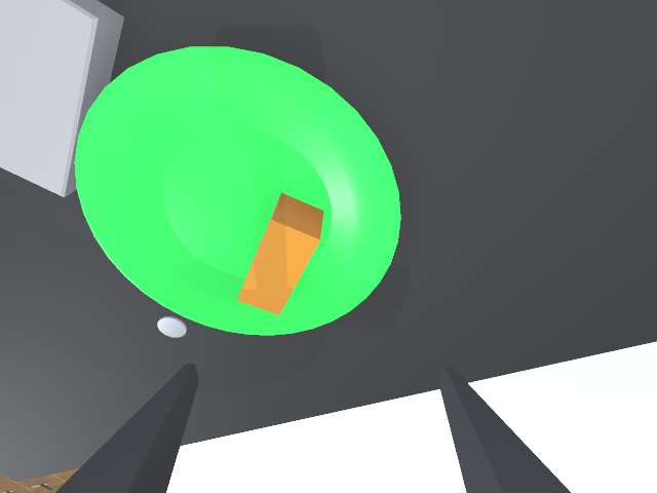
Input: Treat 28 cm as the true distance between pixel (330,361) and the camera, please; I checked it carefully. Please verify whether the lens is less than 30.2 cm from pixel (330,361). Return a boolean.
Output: True
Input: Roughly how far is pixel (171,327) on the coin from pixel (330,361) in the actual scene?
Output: 12.6 cm.
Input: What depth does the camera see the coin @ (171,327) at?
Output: 26.4 cm.
